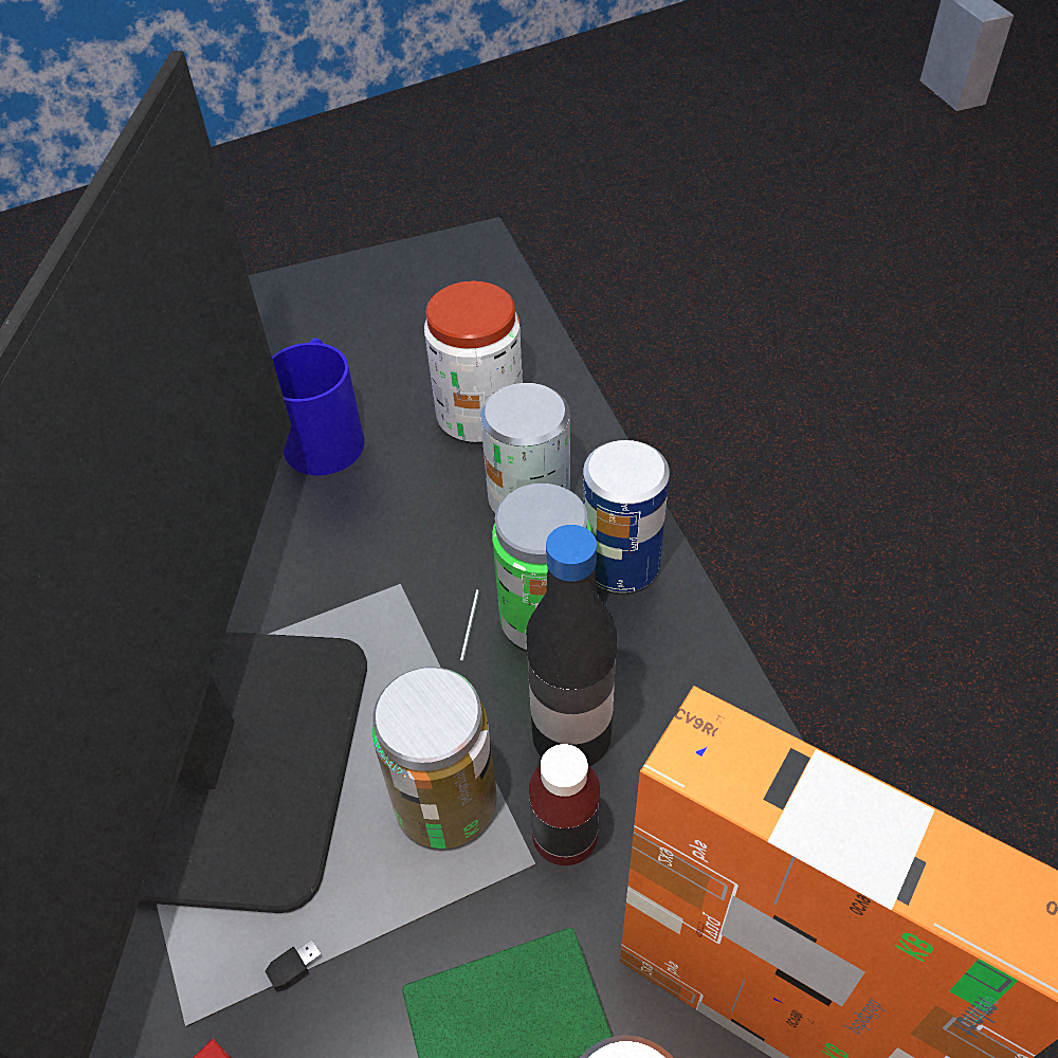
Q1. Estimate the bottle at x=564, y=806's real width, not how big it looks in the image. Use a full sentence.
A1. In reality, the bottle at x=564, y=806 is 4.4 cm wide.

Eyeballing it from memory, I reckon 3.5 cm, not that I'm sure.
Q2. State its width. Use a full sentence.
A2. The bottle at x=564, y=806 has a width of 4.4 cm.

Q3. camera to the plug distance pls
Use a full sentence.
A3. The z-distance from the camera to the plug is 69.3 cm.

